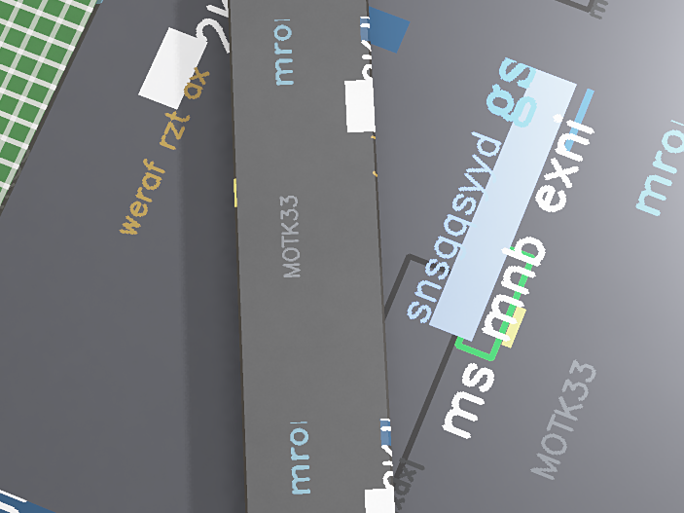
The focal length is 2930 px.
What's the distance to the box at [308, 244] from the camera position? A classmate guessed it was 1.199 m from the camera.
0.928 m
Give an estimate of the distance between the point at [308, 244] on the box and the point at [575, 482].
0.116 m
